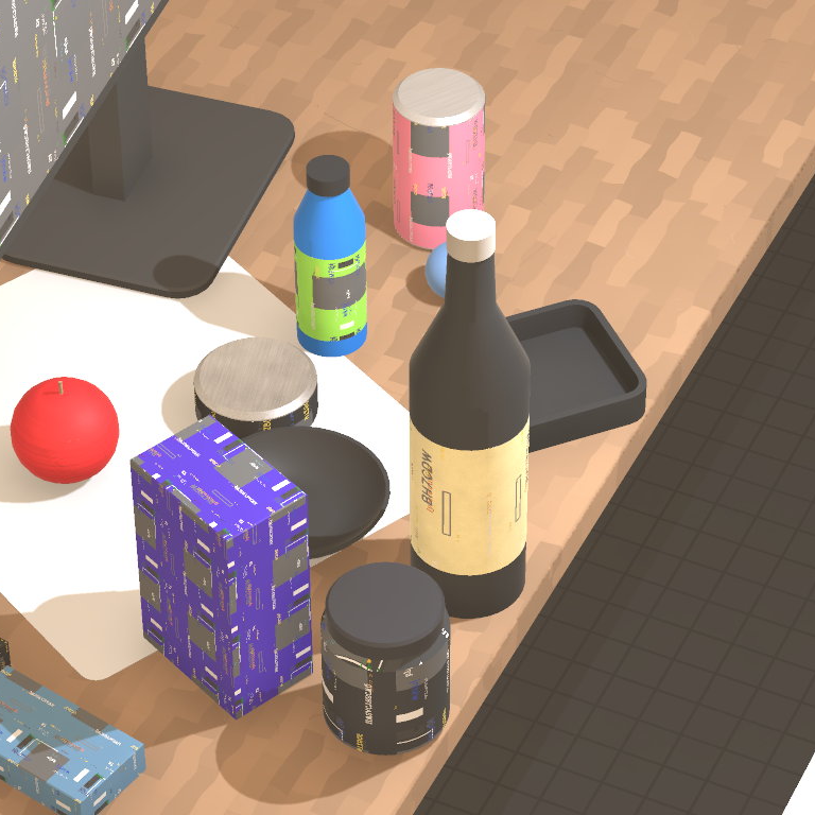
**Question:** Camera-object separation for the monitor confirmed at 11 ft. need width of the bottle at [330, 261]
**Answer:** 0.2 ft

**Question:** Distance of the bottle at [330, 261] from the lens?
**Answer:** 10.3 ft

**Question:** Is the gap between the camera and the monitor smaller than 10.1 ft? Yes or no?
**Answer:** no

